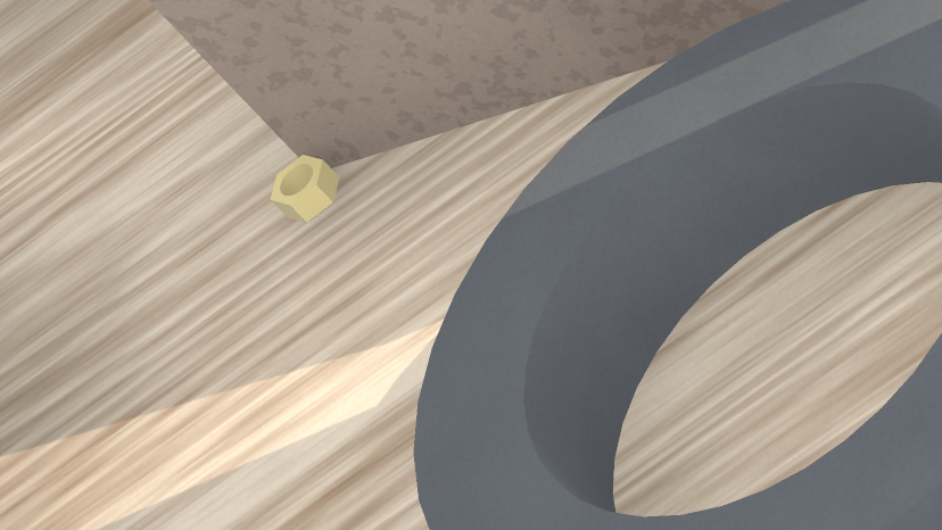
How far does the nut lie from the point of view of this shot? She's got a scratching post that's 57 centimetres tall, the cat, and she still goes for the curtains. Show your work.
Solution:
Real size: about 1.1 cm
Edge pixels: (279, 209), (330, 168)
Size in pixels = sqrt((330 - 279)^2 + (209 - 168)^2) = 65 px
Focal length: about 4550 px
Depth = focal length * real size / size in pixels = 4550 * 1.1 / 65 = 77.0 cm
